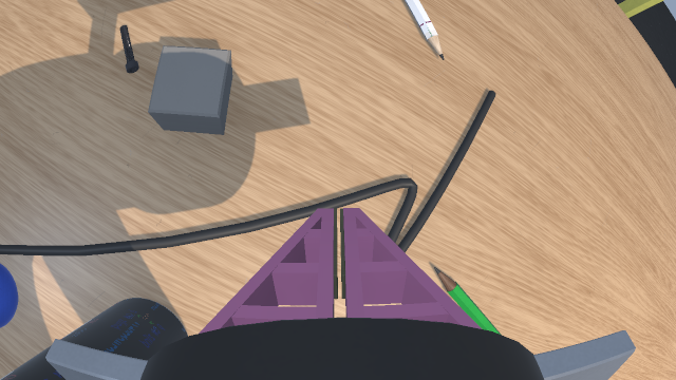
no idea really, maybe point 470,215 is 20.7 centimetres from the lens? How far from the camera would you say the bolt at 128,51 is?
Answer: 15.7 centimetres
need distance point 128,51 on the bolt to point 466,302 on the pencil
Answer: 25 centimetres
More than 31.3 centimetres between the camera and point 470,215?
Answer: No
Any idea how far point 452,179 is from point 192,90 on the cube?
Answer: 15.8 centimetres
